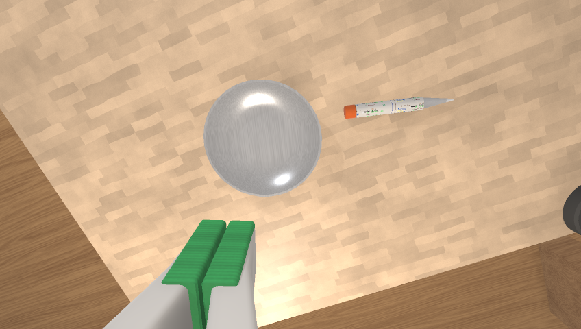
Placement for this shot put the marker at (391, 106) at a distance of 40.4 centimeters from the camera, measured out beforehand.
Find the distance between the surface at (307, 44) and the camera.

40.3 centimeters

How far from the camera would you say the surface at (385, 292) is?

184.2 centimeters

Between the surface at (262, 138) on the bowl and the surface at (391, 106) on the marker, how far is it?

20.9 centimeters

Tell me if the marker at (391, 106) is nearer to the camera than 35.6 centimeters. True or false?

false

